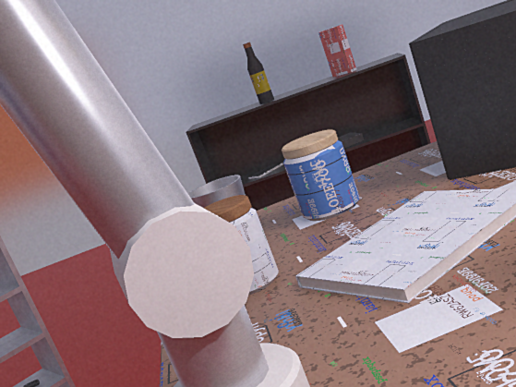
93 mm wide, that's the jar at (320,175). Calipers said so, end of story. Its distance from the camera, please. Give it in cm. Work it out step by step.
True size = 9.3 cm (from the question)
Endpoints: (292, 185), (349, 166)
Size in pixels = √((349 - 292)² + (185 - 166)²) = 60 px
Focal length ≈ 650 px
Distance from the camera = focal length · true size / size in pixels = 650 · 9.3 / 60 = 100.8 cm
